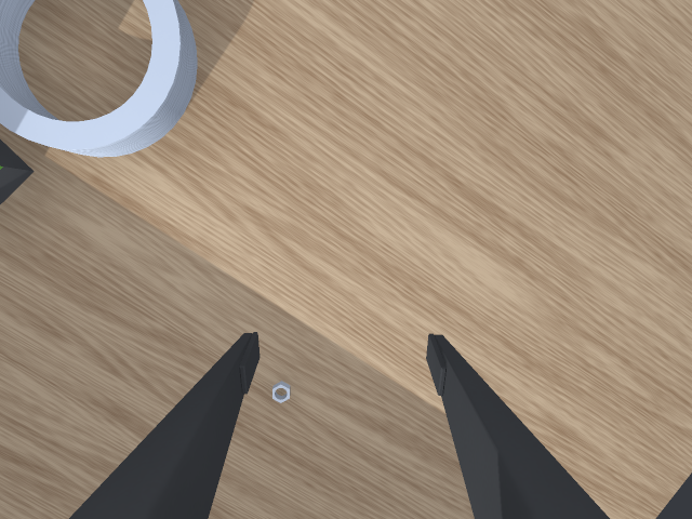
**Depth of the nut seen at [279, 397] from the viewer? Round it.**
22cm

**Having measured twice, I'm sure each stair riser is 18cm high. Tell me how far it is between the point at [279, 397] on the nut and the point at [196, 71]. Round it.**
18cm

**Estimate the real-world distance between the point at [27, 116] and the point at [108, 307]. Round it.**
10cm

